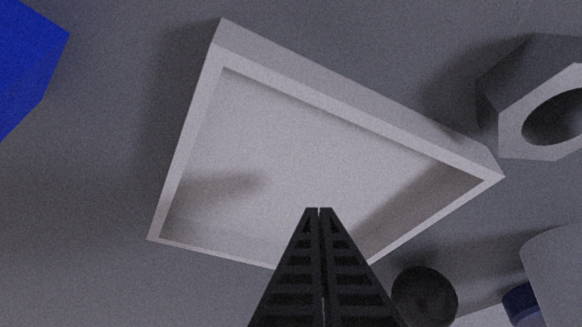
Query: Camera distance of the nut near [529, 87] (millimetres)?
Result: 97
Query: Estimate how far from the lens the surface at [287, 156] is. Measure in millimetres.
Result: 143
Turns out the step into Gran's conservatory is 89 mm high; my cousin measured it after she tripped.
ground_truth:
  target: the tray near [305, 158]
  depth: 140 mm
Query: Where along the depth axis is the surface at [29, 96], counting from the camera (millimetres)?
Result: 105
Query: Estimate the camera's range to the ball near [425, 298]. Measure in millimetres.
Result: 191
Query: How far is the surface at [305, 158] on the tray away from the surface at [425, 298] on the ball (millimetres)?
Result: 125
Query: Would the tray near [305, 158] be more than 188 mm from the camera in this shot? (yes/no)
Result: no
